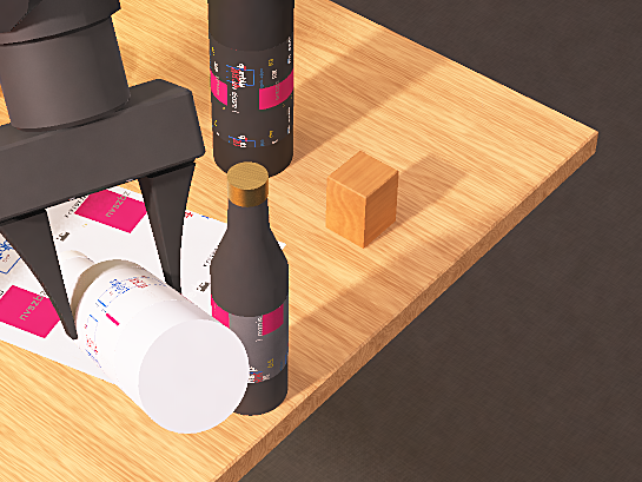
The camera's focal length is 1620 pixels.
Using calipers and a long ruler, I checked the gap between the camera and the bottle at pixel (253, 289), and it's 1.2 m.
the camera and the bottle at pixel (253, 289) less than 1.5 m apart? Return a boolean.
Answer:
True
